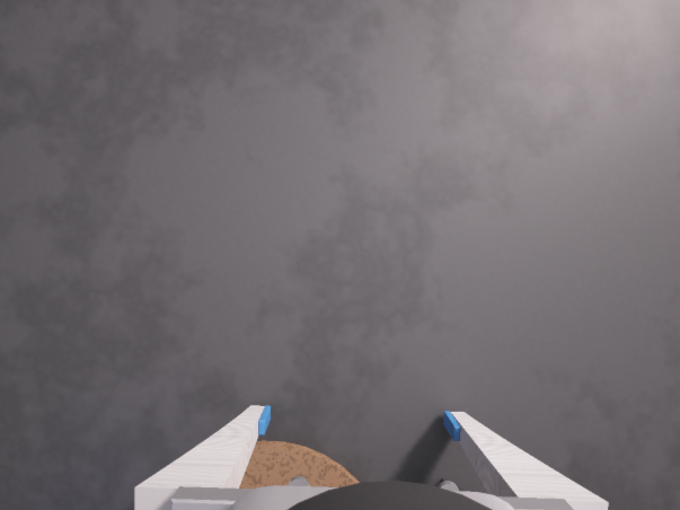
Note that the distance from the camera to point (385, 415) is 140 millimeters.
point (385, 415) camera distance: 140 millimeters
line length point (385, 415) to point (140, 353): 84 millimeters
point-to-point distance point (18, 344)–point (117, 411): 40 millimeters
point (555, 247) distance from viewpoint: 143 millimeters
